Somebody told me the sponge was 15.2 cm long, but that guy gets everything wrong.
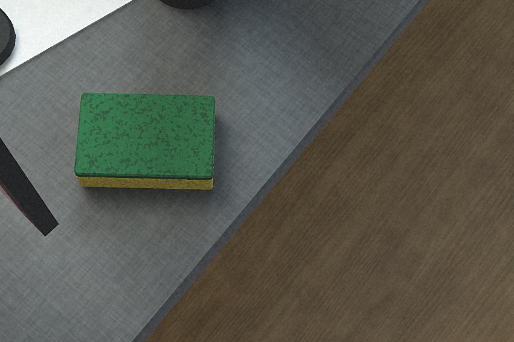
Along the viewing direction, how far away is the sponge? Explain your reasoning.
Actual span ~ 8.5 cm
Edges: (77, 139), (214, 142)
Span in pixels = sqrt((214 - 77)**2 + (142 - 139)**2) = 137 px
Focal length ~ 790 px
Depth = focal length * actual span / span in pixels = 790 * 8.5 / 137 = 49.0 cm
